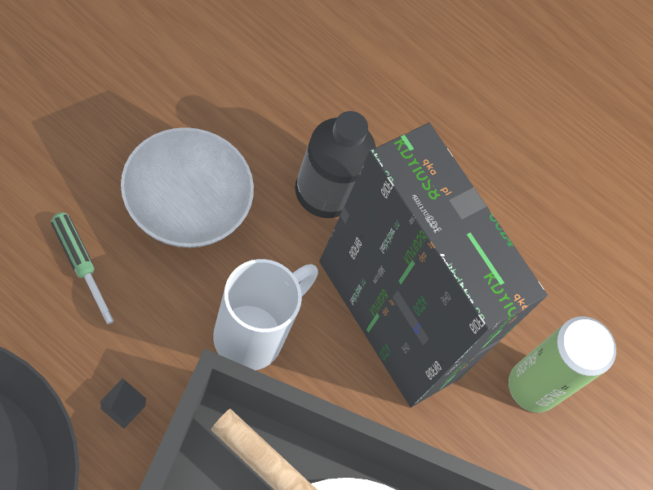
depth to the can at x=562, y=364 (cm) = 91
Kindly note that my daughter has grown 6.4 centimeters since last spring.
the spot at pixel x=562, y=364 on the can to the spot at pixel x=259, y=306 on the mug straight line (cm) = 28
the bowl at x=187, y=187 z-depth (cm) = 104
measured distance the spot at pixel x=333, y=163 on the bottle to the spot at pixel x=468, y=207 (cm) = 18
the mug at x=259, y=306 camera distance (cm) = 100
